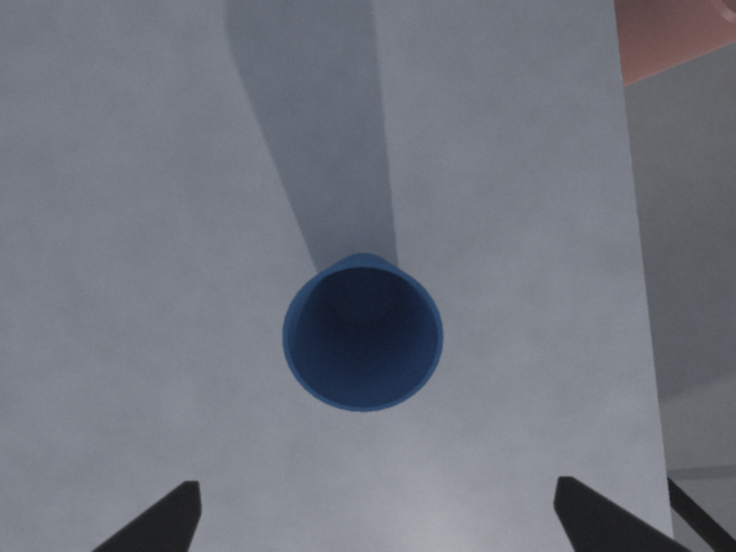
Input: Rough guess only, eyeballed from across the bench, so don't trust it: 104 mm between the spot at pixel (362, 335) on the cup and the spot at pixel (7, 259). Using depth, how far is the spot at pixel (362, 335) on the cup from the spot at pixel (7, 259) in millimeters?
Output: Around 292 mm, point to point.
